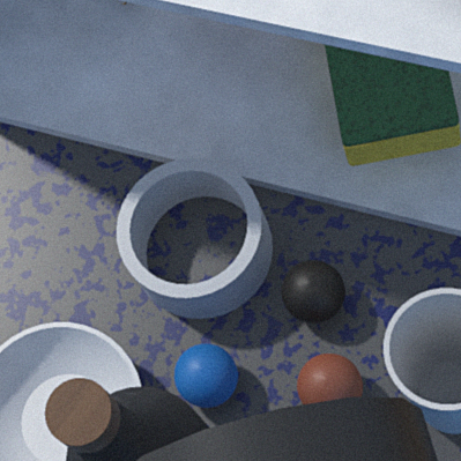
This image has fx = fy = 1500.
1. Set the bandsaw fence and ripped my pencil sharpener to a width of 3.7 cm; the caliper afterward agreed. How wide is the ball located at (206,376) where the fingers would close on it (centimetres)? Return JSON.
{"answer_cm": 3.8}
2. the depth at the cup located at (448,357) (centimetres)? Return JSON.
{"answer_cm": 91.5}
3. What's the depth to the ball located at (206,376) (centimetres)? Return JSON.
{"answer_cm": 91.6}
